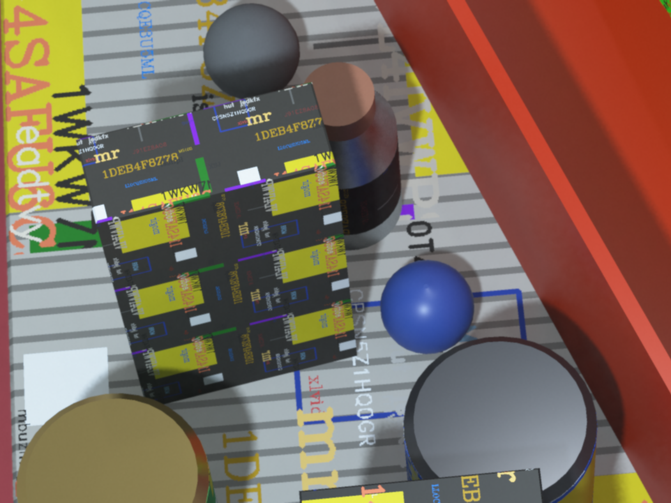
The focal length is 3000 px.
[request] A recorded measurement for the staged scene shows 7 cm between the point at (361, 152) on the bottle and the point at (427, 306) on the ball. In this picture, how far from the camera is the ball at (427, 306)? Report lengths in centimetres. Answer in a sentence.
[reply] The ball at (427, 306) sits 124.1 centimeters from the camera.
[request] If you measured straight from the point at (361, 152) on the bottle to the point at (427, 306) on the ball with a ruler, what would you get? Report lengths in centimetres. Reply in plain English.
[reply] Straight-line distance, the point at (361, 152) on the bottle to the point at (427, 306) on the ball: 7 centimeters.
